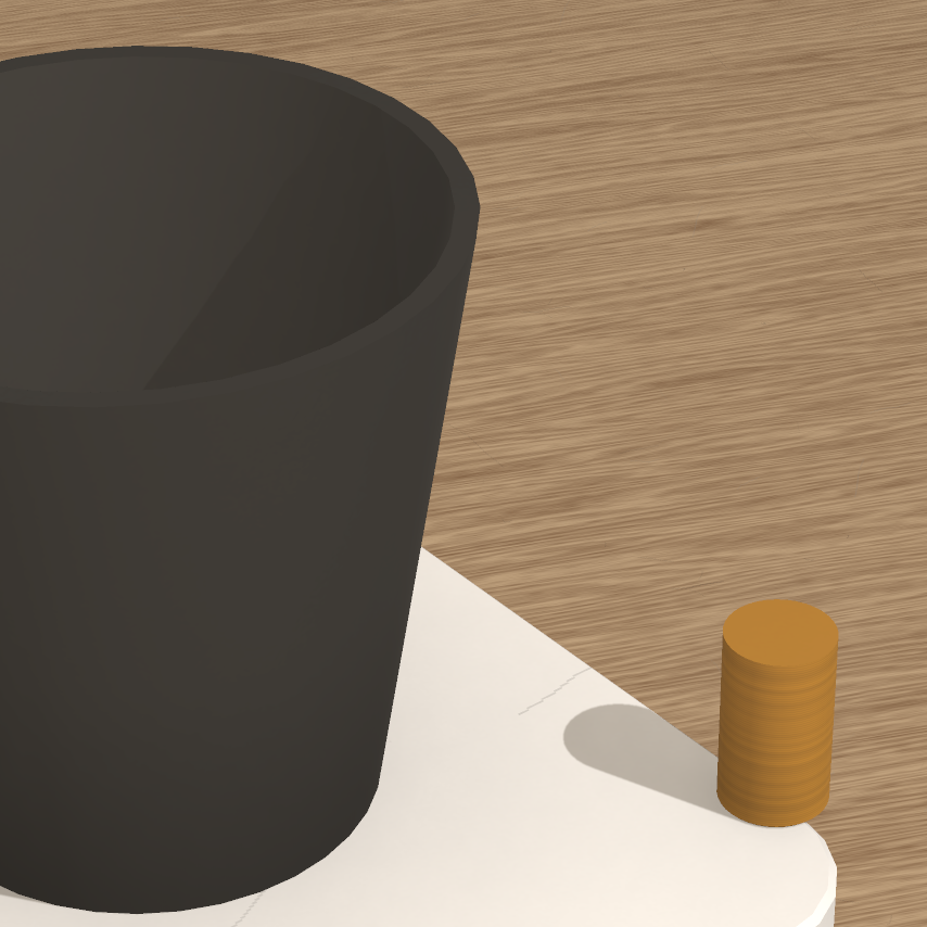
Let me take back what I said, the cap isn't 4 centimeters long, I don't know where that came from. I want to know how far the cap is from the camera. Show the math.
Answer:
Actual size ≈ 2.9 cm
Endpoints: (771, 826), (782, 599)
Size in pixels = sqrt((782 - 771)^2 + (826 - 599)^2) = 227 px
Focal length ≈ 4000 px
Distance from the camera = focal length * actual size / size in pixels = 4000 * 2.9 / 227 = 51.1 cm
